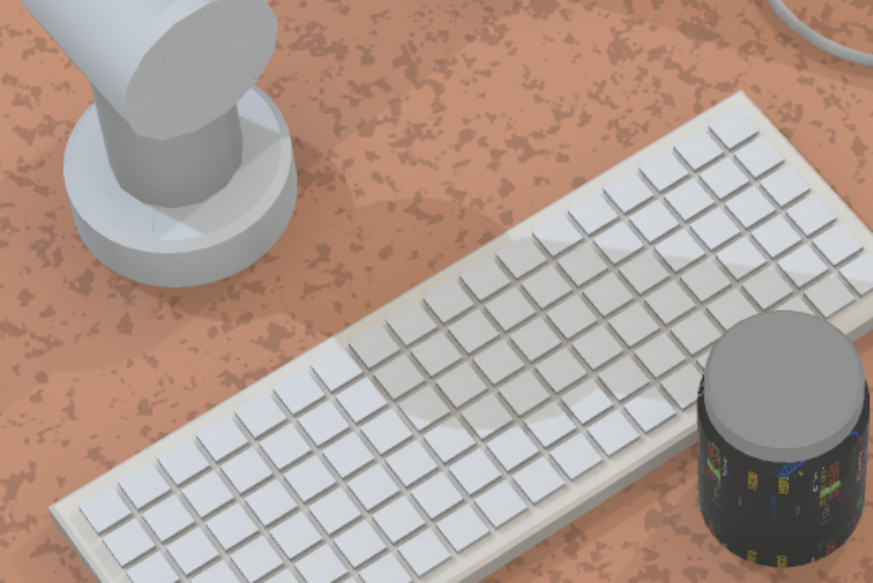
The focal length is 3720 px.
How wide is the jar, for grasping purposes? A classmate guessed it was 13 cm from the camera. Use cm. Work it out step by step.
Depth ≈ 148.1 cm
Edges: (698, 438), (867, 438)
Span in the image = 867 - 698 = 169 px
Actual span = depth × span in the image / focal length = 148.1 × 169 / 3720 = 6.7 cm
